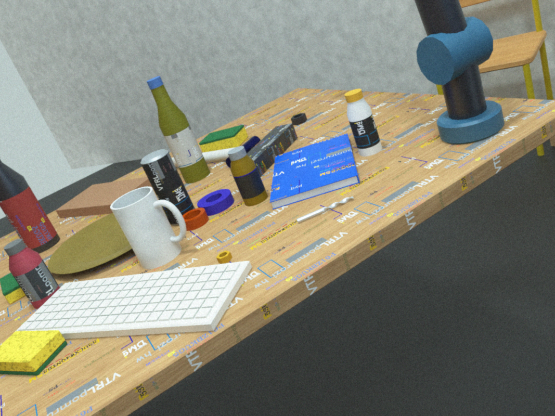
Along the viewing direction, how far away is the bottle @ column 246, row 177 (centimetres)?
about 92.9 cm
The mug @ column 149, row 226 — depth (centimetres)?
about 84.1 cm
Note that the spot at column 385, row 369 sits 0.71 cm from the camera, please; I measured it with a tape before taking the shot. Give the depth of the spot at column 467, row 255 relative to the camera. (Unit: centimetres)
about 202.2 cm
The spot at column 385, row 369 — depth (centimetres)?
That 0.71 cm doesn't fit this picture. I'd estimate 165.7 cm.
